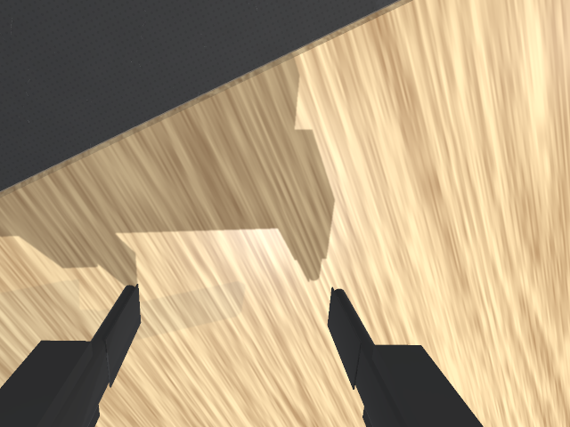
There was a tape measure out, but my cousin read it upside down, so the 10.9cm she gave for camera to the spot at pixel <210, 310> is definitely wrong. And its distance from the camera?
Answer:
18.2cm
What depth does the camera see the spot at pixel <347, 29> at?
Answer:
14.7cm
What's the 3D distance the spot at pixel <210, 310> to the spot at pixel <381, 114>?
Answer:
12.8cm
